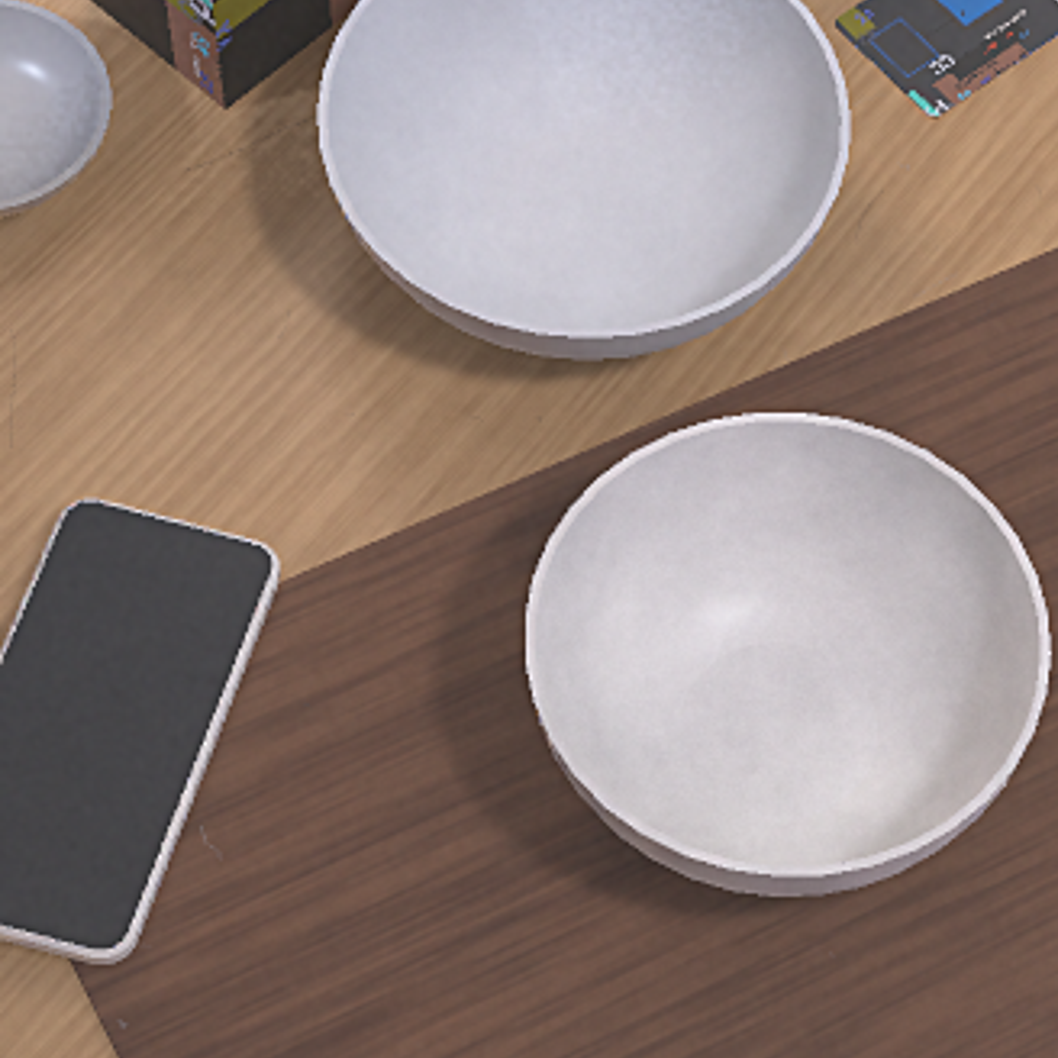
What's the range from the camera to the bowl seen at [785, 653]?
119.7 centimeters

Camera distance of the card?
133.8 centimeters

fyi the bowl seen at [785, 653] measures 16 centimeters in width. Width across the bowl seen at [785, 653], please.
16 centimeters

